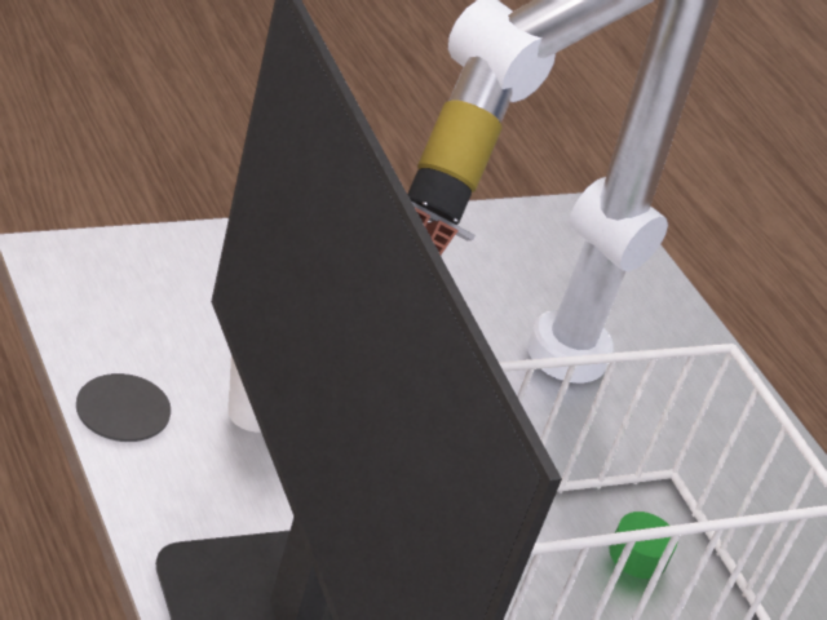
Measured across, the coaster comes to 0.09 m.
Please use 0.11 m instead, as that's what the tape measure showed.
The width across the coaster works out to 0.11 m.
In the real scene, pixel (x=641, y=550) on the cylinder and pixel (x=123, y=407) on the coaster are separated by 0.63 m, point to point.
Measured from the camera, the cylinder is 1.95 m away.
